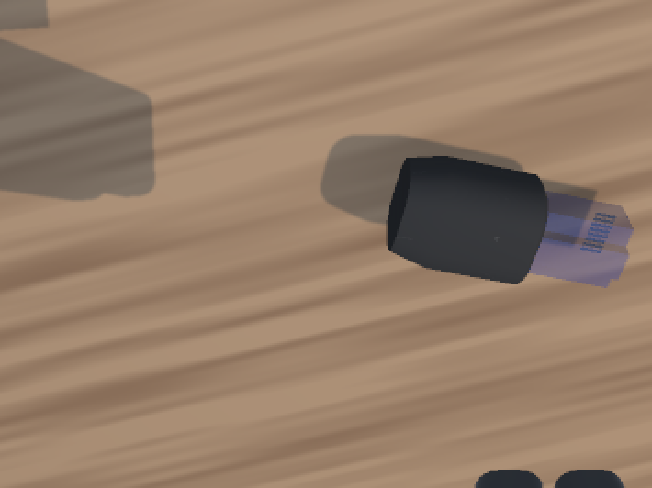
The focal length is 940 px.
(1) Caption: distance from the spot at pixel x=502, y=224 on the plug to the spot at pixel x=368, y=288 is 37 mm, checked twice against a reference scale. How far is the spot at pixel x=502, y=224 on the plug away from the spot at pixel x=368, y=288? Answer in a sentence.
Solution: It's 37 mm, as stated.
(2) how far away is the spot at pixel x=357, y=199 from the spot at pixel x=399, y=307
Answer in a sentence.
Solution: I get 26 mm.
